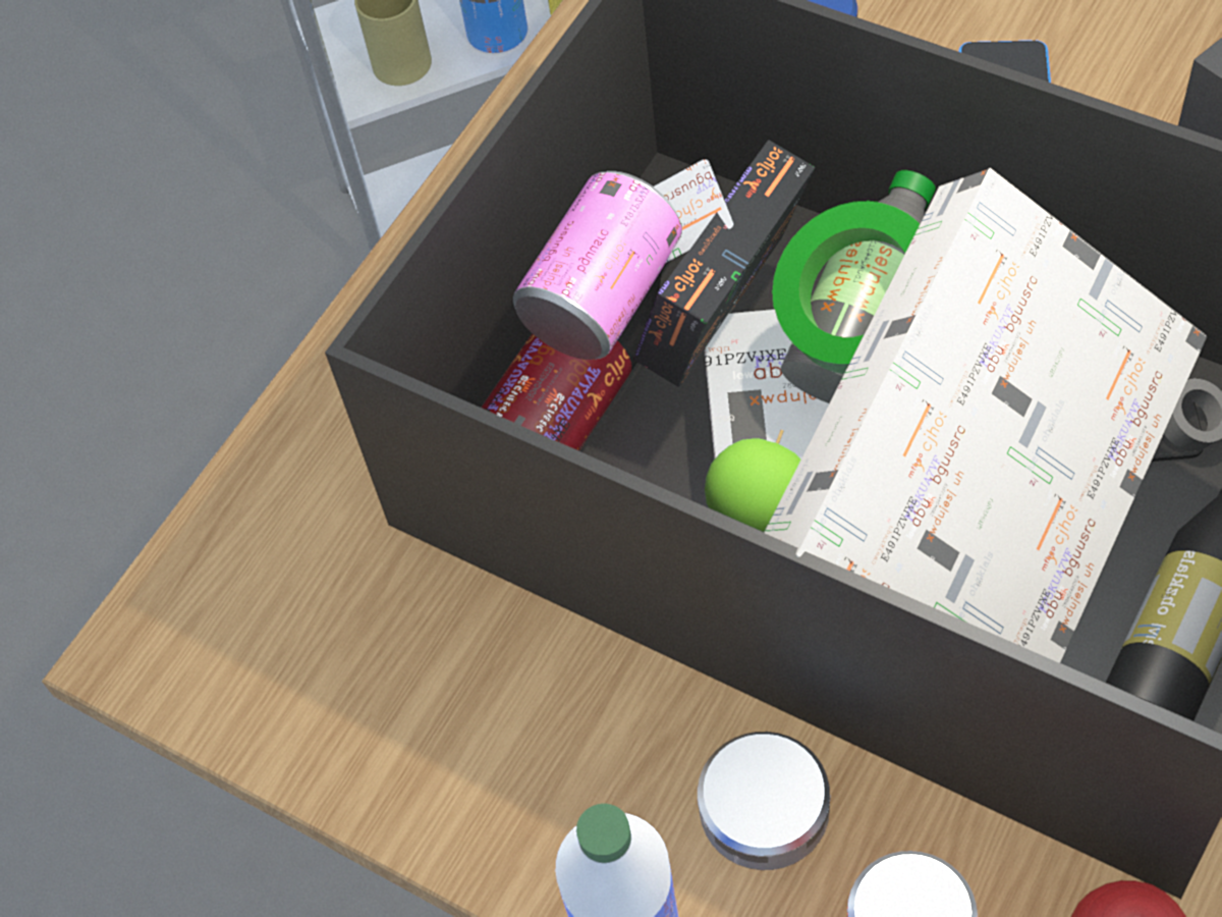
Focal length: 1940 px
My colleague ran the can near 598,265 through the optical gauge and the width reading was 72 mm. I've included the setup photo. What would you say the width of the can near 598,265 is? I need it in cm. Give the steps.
Actual size ≈ 7.2 cm (as stated)
So the width is 7.2 cm.
